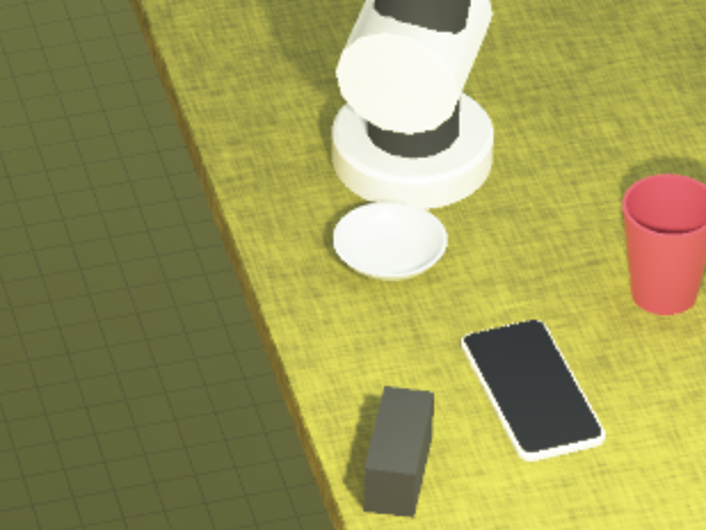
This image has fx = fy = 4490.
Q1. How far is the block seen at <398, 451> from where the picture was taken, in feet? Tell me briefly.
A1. 11.1 ft from the camera.

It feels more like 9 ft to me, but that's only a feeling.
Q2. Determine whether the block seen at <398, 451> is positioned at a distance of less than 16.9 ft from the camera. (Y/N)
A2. Y

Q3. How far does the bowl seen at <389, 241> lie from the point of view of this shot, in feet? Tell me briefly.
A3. About 11.9 ft.

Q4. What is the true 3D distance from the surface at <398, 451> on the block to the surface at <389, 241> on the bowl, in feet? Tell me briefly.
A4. Looks like 1 ft.

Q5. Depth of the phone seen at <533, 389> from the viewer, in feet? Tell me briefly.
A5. Close to 11.4 ft.

